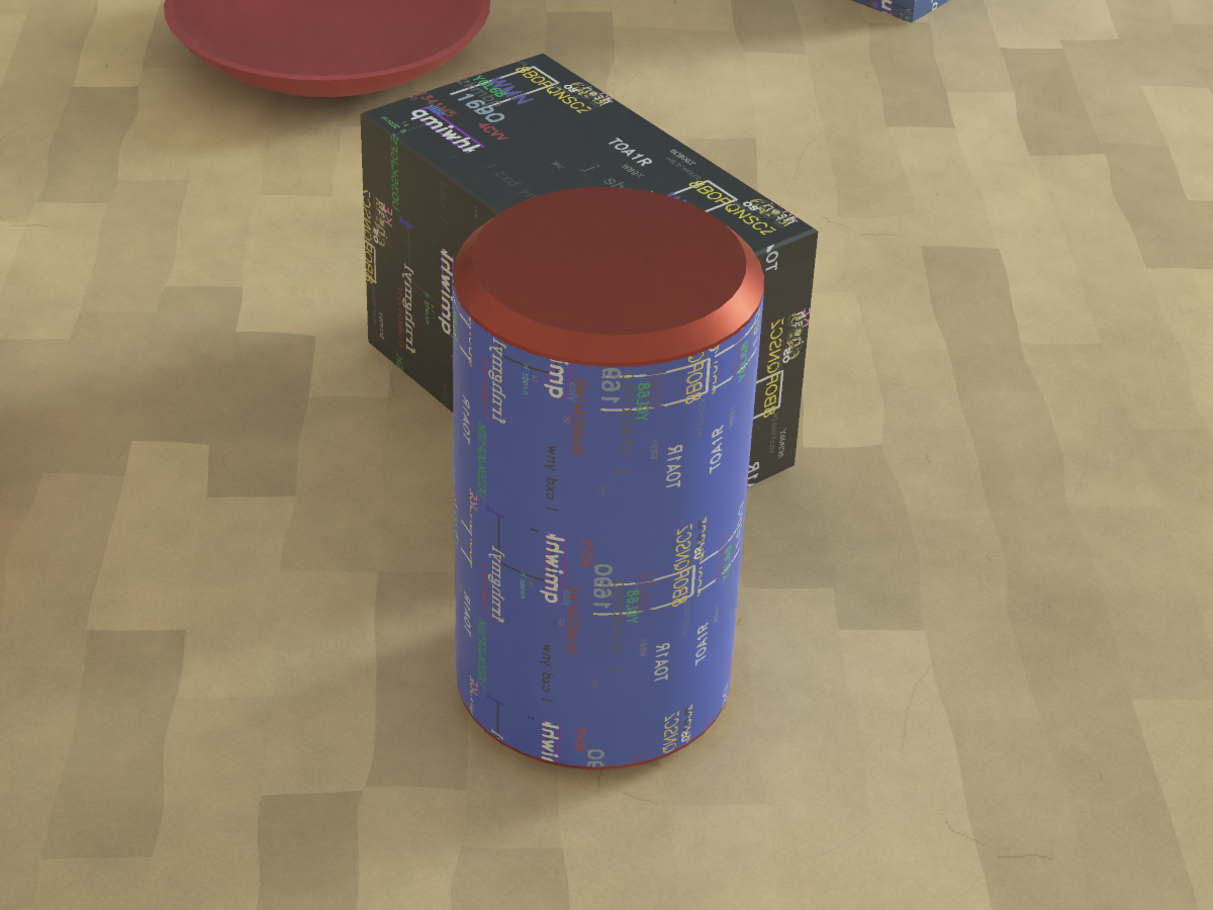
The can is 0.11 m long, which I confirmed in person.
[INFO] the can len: 0.11 m
